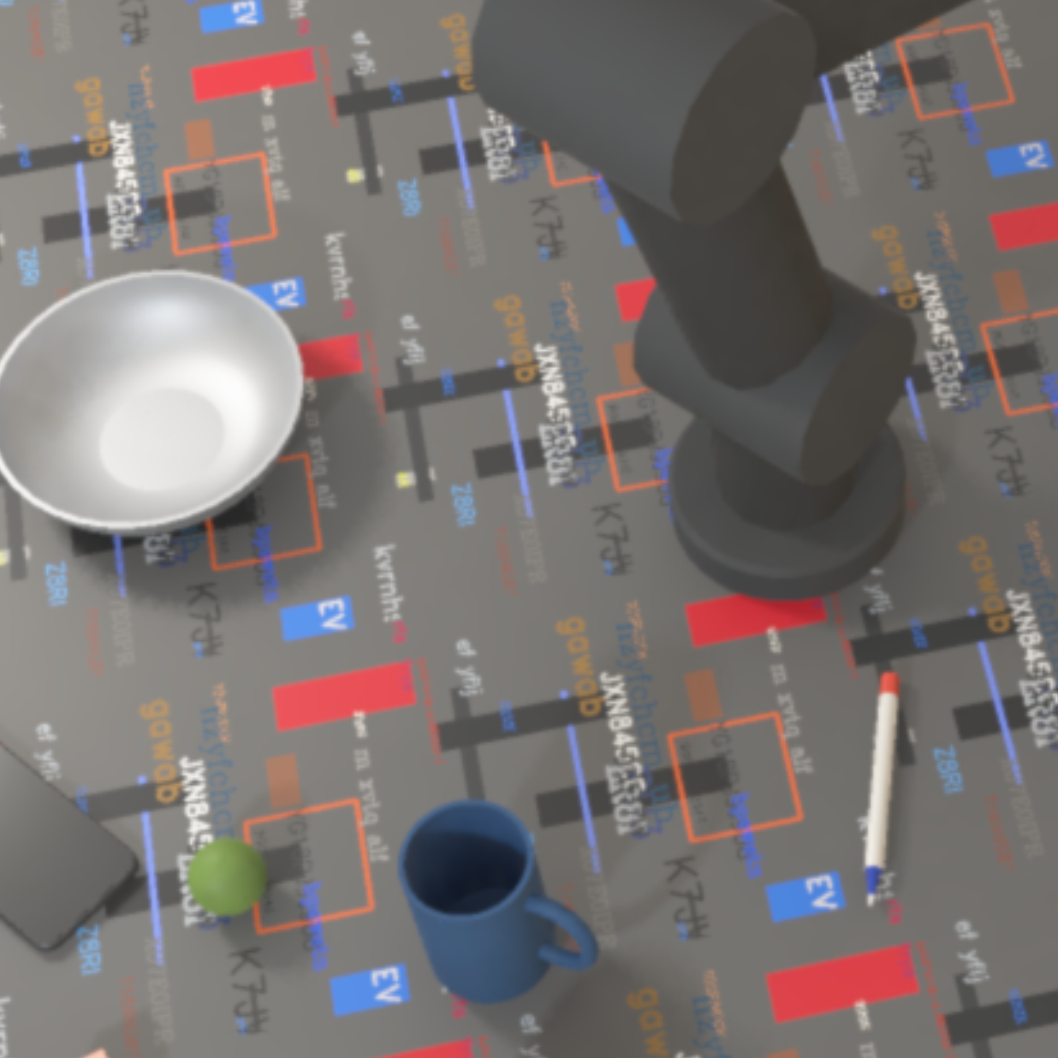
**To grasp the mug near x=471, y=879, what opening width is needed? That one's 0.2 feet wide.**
0.2 feet

